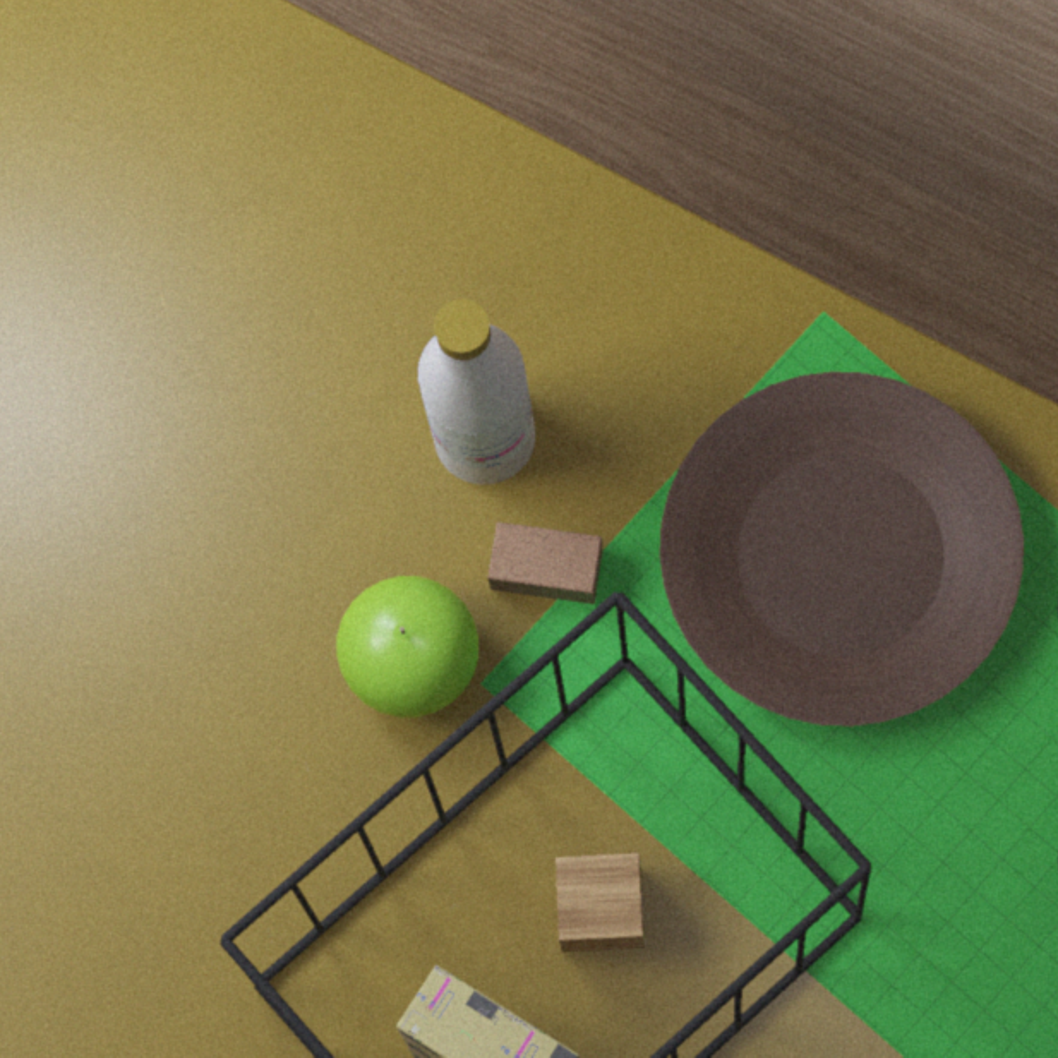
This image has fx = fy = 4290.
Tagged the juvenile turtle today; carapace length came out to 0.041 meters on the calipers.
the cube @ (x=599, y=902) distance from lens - 2.43 meters.
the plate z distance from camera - 2.53 meters.
